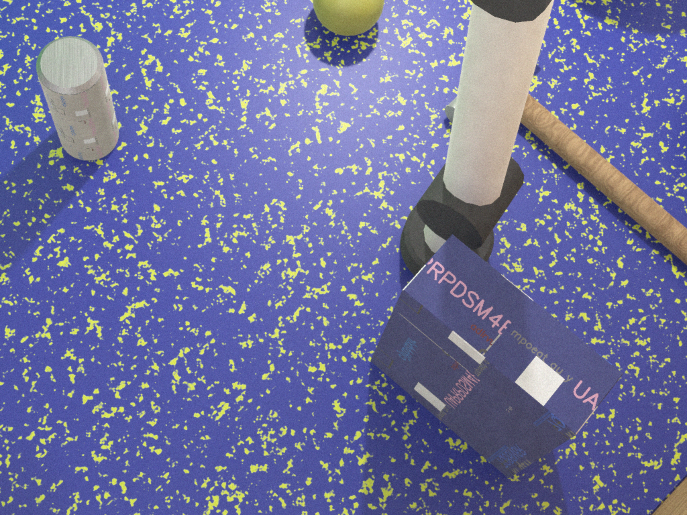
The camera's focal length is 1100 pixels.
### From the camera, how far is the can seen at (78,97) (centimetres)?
About 88.6 cm.

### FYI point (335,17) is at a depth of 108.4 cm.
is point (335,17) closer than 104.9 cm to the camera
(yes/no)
No.

